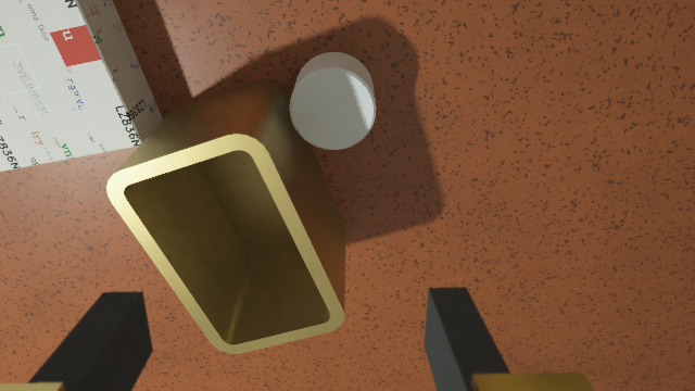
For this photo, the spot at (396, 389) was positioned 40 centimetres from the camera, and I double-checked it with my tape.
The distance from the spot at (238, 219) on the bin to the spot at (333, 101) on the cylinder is 12 centimetres.
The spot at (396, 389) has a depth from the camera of 40 centimetres.
